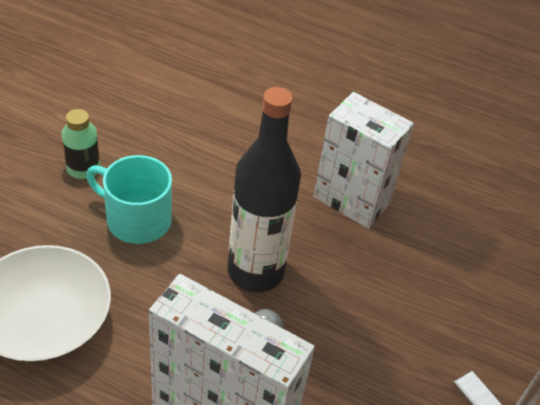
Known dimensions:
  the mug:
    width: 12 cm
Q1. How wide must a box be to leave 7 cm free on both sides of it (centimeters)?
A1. 26

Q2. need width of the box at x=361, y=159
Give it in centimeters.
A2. 15

